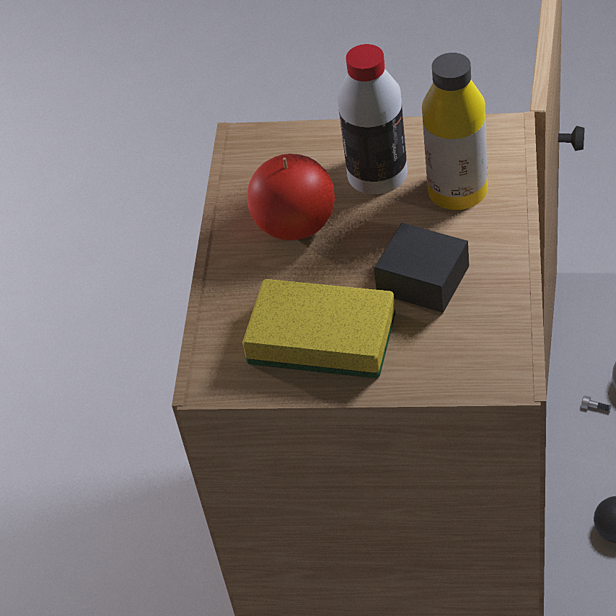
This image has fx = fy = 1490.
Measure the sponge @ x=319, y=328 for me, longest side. Approx. 10.8 centimeters.
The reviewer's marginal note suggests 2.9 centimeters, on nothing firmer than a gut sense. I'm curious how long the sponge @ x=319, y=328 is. Approx. 10.8 centimeters.
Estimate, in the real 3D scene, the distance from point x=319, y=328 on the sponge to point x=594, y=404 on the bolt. Approx. 65.8 centimeters.
